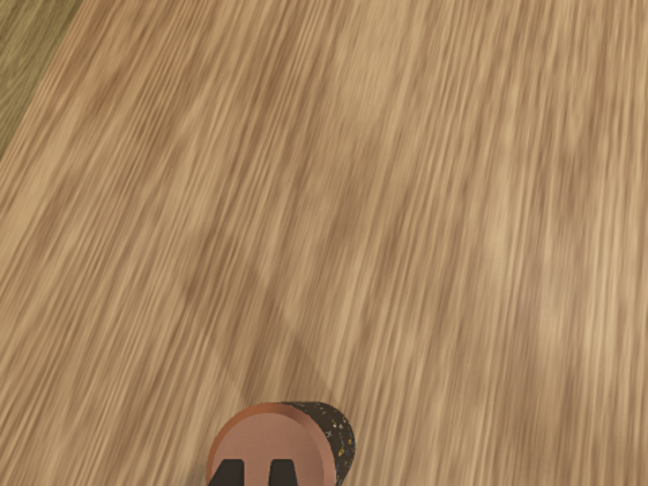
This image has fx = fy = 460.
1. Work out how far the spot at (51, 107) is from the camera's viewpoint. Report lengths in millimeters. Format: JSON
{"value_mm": 427}
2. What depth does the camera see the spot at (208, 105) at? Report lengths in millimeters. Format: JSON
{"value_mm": 404}
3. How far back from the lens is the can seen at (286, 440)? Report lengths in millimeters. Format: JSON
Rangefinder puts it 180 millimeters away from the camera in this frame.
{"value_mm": 180}
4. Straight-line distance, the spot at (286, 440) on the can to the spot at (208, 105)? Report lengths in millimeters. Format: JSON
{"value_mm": 313}
